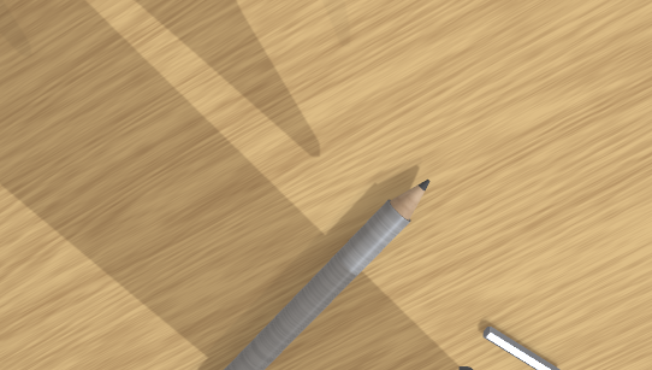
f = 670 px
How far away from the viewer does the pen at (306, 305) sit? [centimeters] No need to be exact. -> 23 cm
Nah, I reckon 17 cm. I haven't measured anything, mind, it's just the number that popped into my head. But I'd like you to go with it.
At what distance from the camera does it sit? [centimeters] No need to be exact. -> 23 cm
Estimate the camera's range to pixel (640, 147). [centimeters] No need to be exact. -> 22 cm
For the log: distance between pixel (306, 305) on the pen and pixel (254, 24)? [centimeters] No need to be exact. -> 10 cm
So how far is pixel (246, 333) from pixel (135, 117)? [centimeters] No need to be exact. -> 9 cm
